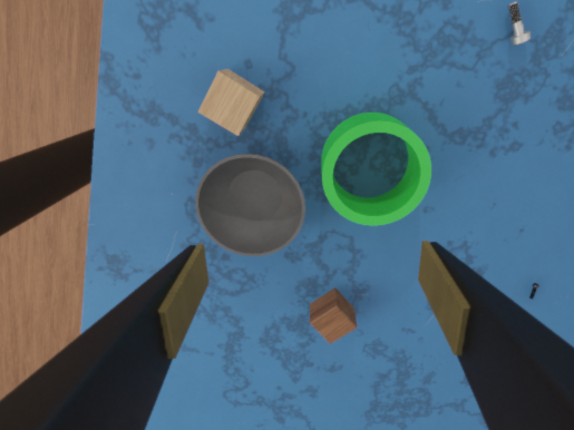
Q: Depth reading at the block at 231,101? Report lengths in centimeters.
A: About 32.6 cm from the camera.
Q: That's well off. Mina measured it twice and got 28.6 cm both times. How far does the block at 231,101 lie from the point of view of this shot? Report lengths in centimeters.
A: According to the information above, 28.6 cm.
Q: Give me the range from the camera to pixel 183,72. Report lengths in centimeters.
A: That's 31.3 cm.
